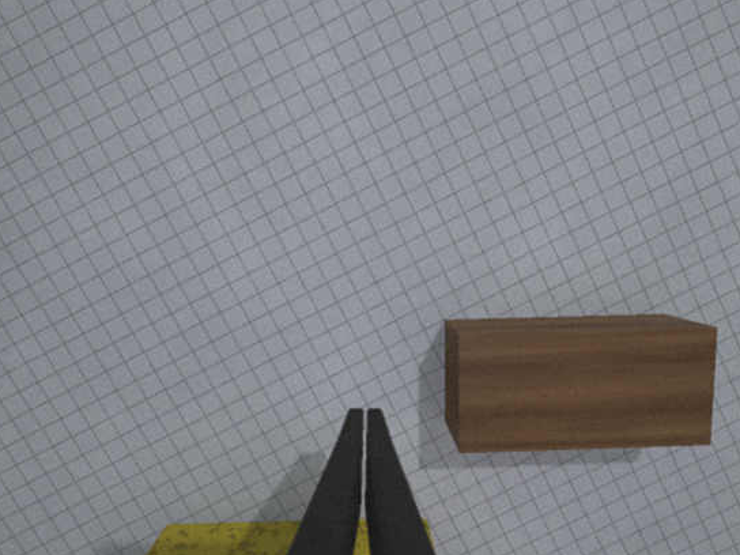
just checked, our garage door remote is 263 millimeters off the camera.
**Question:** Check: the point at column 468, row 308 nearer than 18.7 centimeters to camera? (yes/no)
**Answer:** Yes.

